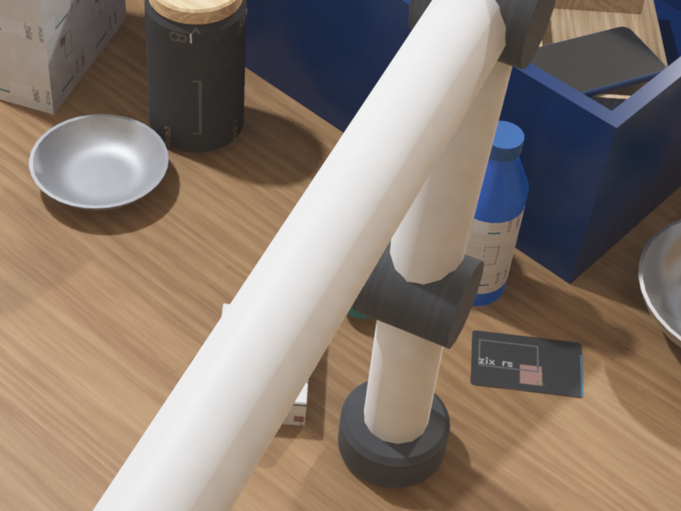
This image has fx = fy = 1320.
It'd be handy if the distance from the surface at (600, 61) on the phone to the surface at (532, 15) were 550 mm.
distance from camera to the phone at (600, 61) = 1196 mm
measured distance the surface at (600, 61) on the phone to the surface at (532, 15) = 541 mm
